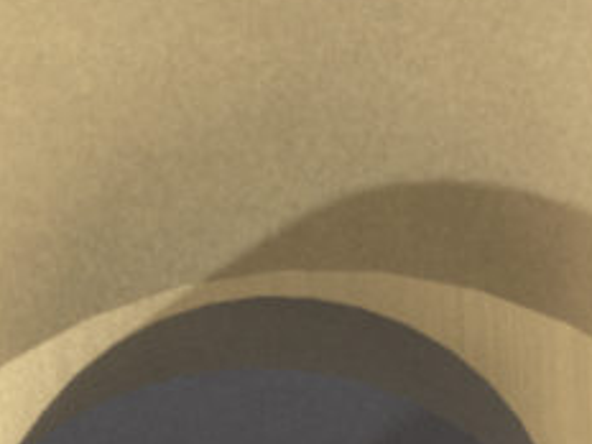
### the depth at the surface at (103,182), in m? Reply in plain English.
The surface at (103,182) is at a depth of 0.101 metres.

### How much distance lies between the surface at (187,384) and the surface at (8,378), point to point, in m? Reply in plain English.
Measured point to point, the surface at (187,384) and the surface at (8,378) are 0.027 metres apart.

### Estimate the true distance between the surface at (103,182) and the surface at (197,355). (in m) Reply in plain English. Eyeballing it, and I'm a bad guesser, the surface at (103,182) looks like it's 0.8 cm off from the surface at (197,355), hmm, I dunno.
The vector from the surface at (103,182) to the surface at (197,355) has a length of 0.017 metres.

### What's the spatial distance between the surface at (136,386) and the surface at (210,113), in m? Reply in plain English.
Measured in 3D, the distance from the surface at (136,386) to the surface at (210,113) is 0.022 metres.

